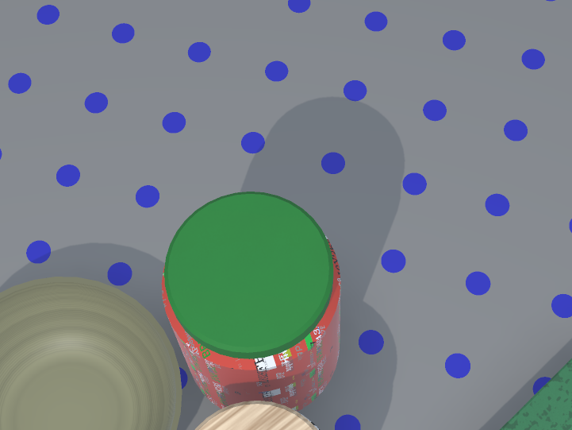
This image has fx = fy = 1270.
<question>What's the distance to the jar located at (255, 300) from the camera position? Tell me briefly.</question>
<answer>The jar located at (255, 300) sits about 0.582 meters away.</answer>
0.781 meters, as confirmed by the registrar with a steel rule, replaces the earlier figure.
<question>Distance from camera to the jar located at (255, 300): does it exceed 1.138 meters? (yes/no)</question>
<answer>No.</answer>
